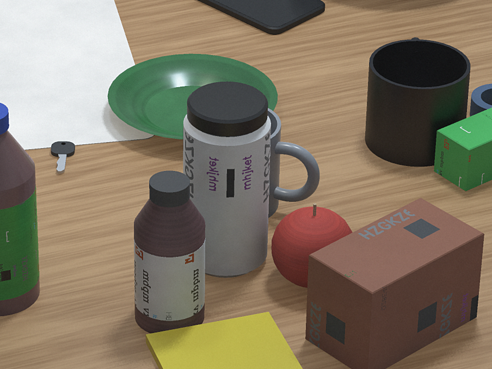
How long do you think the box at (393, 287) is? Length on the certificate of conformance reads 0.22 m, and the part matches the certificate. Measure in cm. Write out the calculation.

True size ≈ 22.0 cm (your figure)
No estimate is needed, so the answer is 22.0 cm.
